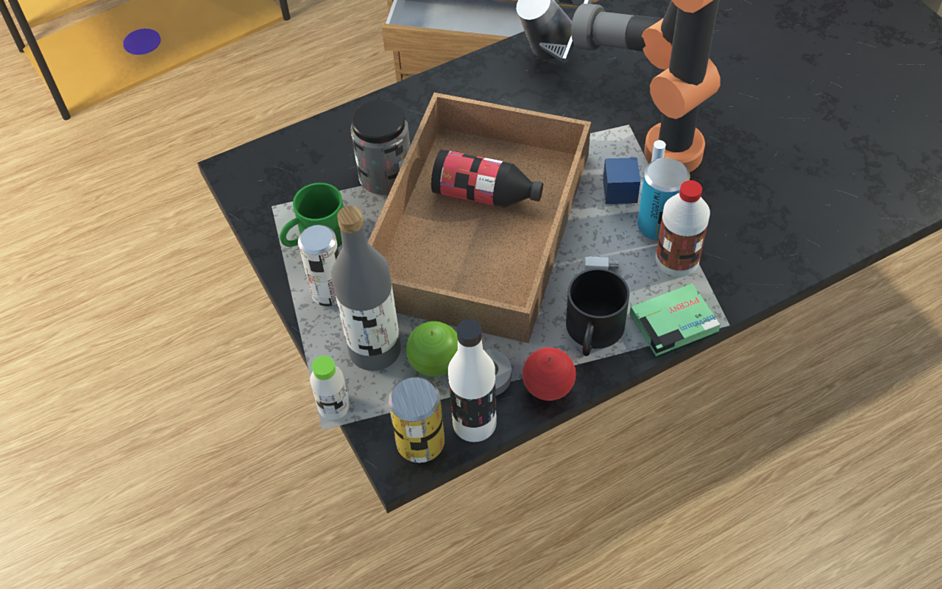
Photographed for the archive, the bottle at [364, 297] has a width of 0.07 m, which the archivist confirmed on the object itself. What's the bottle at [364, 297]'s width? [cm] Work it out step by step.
Real span ≈ 7.0 cm (as stated)
No estimate is needed, so the answer is 7.0 cm.
